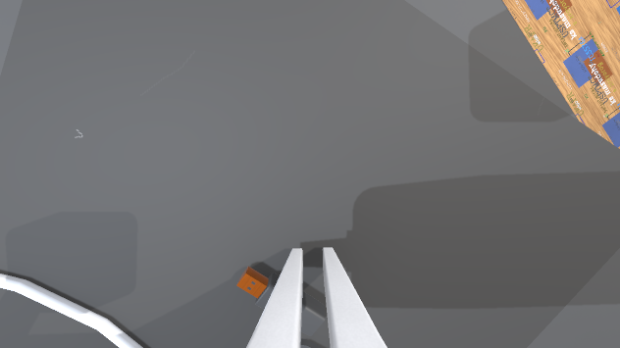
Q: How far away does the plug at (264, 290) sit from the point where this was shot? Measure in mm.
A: around 112 millimetres
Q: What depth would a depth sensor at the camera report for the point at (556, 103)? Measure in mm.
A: around 104 millimetres
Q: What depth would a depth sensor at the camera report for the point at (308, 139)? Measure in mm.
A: around 107 millimetres
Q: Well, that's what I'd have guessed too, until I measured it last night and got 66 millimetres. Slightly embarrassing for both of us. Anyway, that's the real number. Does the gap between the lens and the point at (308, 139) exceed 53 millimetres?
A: yep
